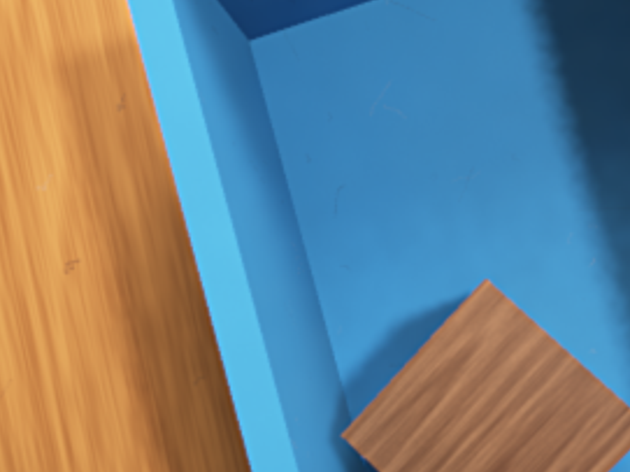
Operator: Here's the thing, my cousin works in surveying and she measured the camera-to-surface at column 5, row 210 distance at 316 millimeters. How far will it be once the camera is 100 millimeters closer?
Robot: 216 millimeters.
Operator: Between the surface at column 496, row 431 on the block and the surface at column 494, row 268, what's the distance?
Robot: 73 millimeters.
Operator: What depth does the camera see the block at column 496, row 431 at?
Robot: 219 millimeters.
